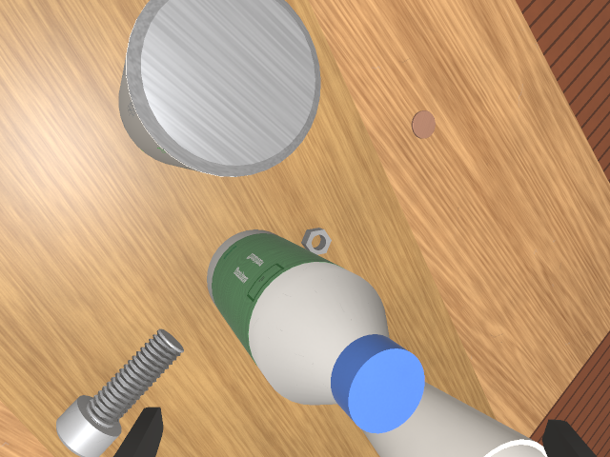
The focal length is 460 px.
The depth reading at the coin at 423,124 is 12.9 inches.
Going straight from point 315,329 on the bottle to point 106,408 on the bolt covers 5.8 inches.
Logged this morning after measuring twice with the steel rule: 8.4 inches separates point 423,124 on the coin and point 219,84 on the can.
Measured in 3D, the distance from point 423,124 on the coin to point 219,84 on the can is 8.4 inches.
